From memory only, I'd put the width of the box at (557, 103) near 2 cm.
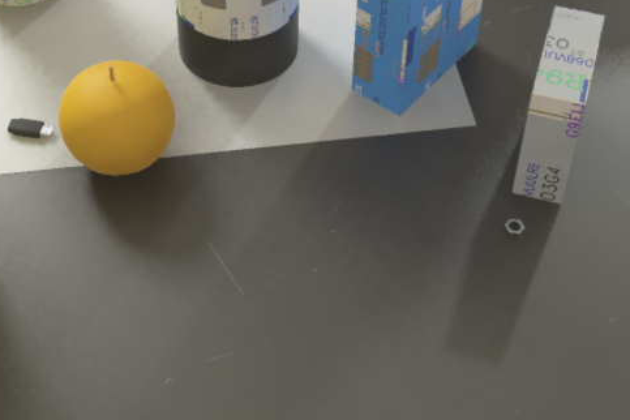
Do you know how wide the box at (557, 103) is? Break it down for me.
Distance from the camera ≈ 68.6 cm
Endpoints: (531, 97), (583, 109)
Size in pixels = √((583 - 531)² + (109 - 97)²) = 53 px
Focal length ≈ 1320 px
Actual size = distance from the camera × size in pixels / focal length = 68.6 × 53 / 1320 = 2.8 cm
